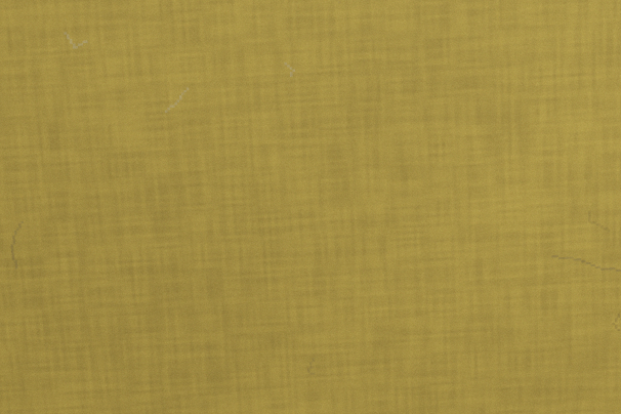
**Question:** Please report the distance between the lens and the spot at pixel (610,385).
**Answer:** Close to 0.659 m.

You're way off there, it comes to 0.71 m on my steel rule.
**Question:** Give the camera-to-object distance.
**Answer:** It's 0.71 m, as stated.

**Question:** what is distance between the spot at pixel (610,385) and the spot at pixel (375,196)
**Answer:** It comes to 0.092 m.

